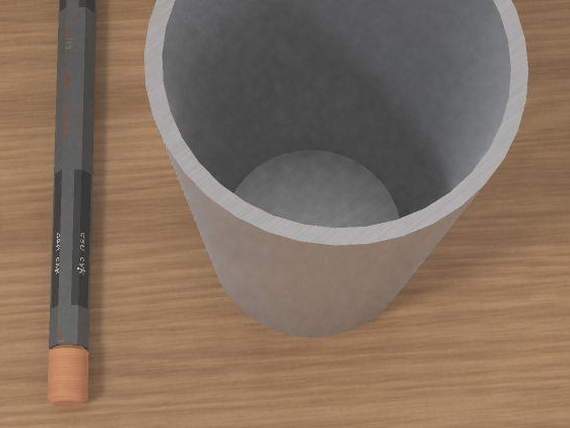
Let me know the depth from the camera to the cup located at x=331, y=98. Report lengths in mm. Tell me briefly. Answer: Looks like 367 mm.
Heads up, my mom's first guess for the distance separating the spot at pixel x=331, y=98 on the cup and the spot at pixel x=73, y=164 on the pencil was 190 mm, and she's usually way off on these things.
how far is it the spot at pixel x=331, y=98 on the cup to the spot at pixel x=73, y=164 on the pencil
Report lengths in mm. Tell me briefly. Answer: Somewhere around 60 mm.
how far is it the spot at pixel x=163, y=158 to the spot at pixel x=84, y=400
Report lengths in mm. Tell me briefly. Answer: That's roughly 59 mm.
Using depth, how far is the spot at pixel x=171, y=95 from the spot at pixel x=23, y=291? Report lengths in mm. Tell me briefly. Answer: Looks like 96 mm.
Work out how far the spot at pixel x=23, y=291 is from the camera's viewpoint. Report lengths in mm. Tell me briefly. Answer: Around 381 mm.
